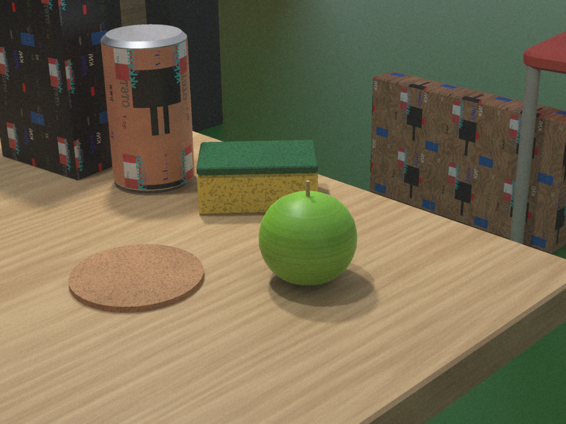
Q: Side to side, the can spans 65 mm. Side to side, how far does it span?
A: 65 mm
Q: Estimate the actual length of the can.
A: 133 mm
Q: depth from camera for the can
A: 704 mm
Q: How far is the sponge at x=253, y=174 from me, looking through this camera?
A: 685 mm
